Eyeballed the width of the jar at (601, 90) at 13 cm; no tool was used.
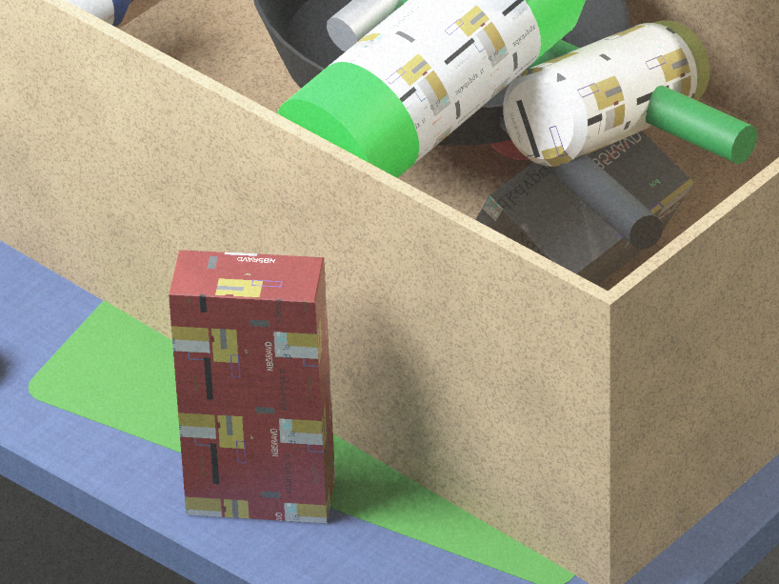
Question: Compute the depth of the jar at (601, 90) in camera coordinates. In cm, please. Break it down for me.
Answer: Actual size ≈ 5.9 cm
Endpoints: (587, 46), (626, 136)
Size in the image = sqrt((626 - 587)^2 + (136 - 46)^2) = 98 px
Focal length ≈ 4640 px
Distance = focal length * actual size / size in the image = 4640 * 5.9 / 98 = 279.3 cm
